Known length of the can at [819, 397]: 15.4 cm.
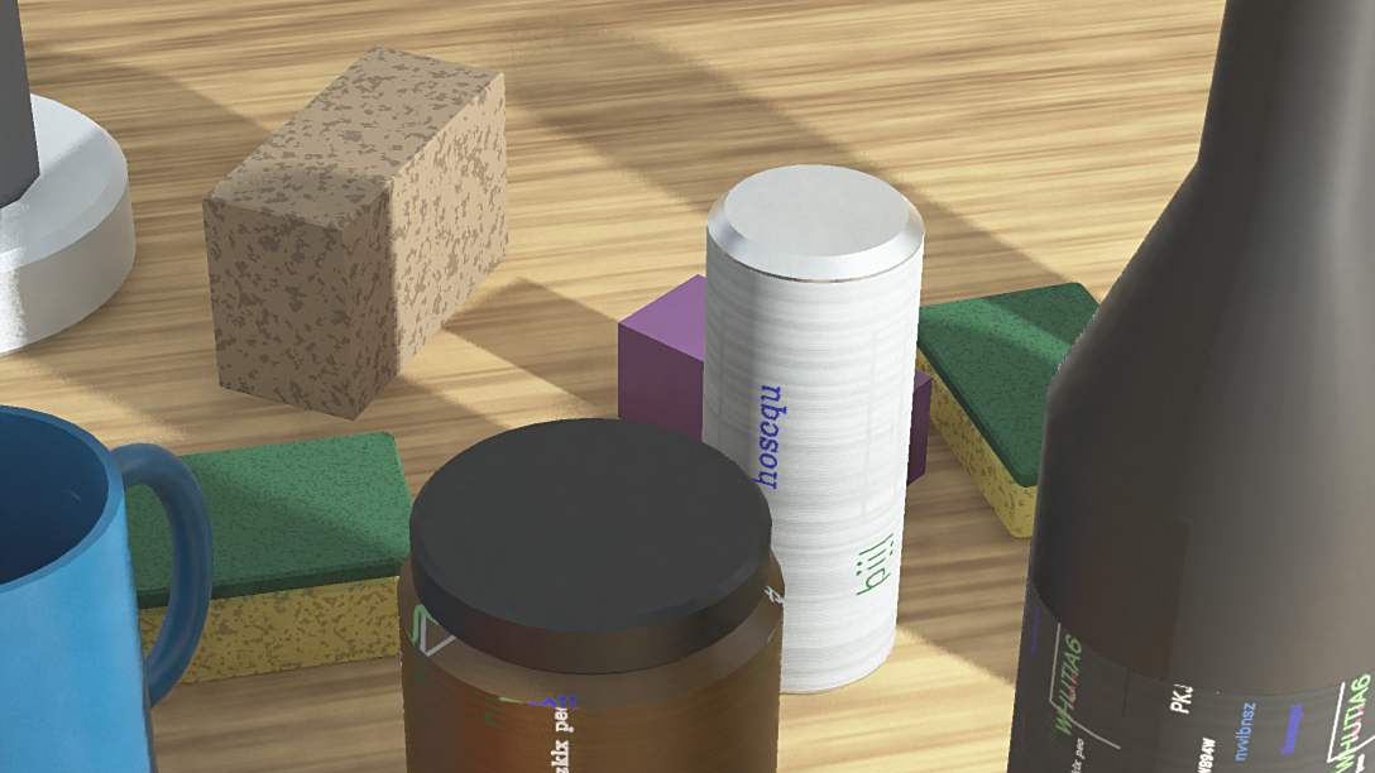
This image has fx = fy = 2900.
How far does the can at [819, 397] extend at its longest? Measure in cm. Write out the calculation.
Actual size ≈ 15.4 cm (your figure)
Answer: 15.4 cm
